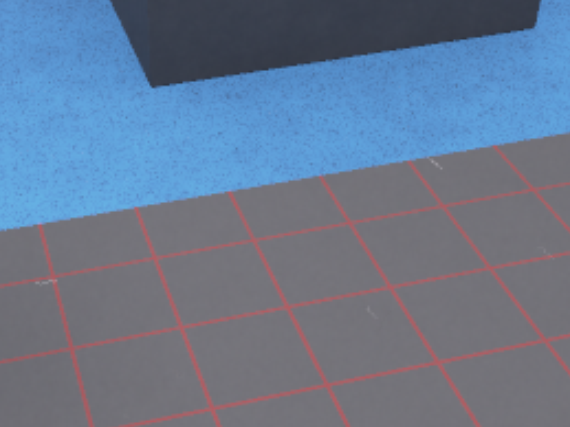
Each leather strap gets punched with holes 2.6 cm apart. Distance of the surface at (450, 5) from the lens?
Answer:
157.8 cm
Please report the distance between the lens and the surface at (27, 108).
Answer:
143.9 cm
